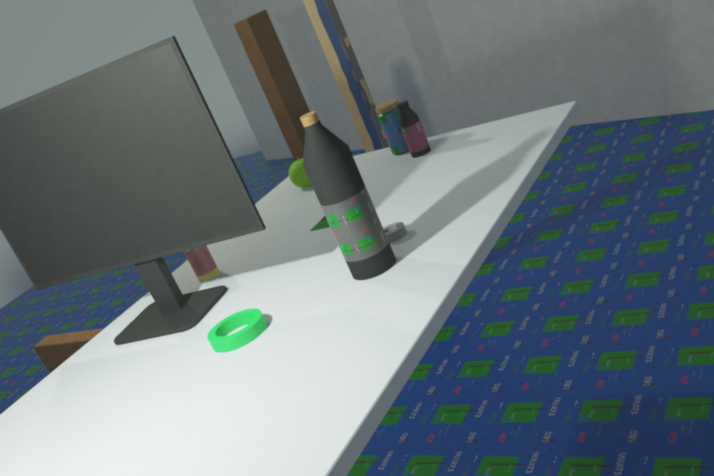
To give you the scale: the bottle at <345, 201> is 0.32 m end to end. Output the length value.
0.32 m
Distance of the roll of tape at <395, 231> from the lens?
1.58 m
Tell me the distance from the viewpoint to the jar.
2.12 m
